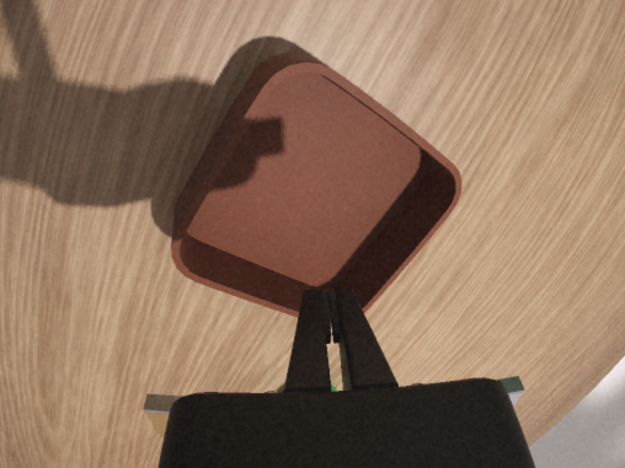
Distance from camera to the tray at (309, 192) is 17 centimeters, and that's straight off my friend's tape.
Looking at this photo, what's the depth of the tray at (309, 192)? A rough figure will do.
17 centimeters, as you mentioned.
